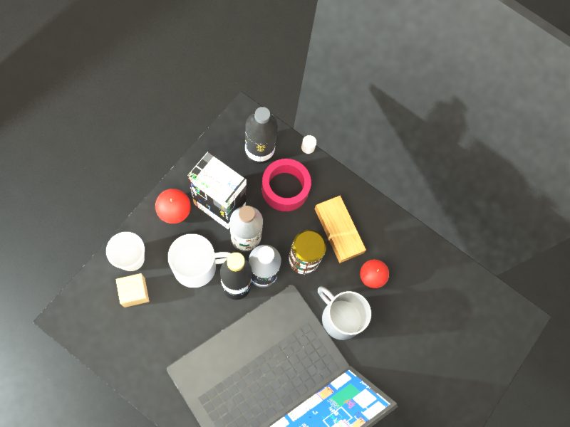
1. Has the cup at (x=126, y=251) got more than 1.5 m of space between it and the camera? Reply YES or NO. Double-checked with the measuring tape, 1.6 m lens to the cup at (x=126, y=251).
YES
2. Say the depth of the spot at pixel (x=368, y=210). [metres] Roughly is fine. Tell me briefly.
1.7 m from the camera.
